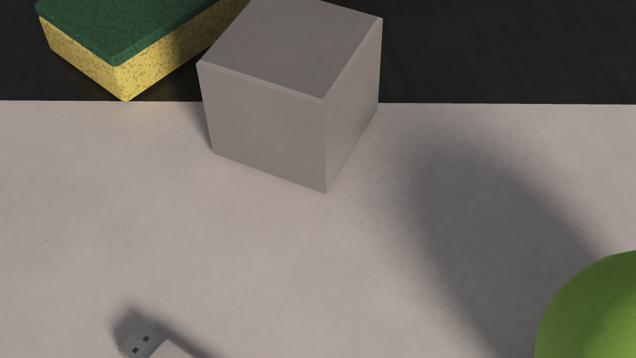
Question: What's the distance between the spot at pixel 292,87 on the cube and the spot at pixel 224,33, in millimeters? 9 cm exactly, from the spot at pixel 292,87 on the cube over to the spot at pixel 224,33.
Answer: I get 90 millimetres.

